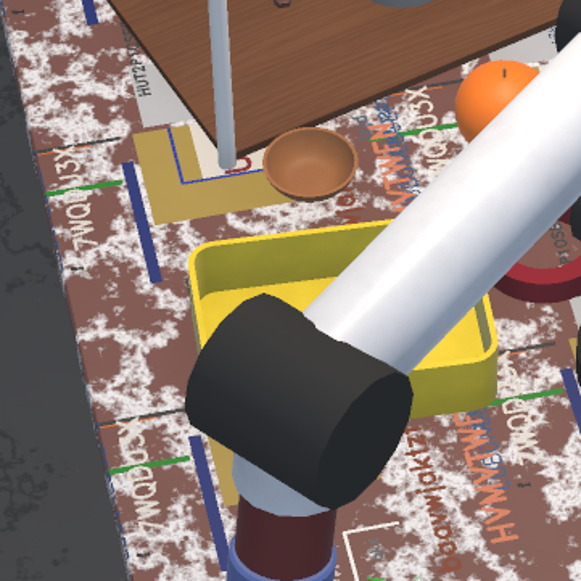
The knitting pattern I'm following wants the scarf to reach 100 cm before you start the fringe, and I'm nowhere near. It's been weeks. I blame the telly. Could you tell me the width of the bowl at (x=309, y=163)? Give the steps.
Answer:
Depth ≈ 364.2 cm
Edge pixels: (263, 164), (356, 164)
Apparent span = 356 − 263 = 93 px
Focal length ≈ 4390 px
True span = depth × apparent span / focal length = 364.2 × 93 / 4390 = 7.7 cm
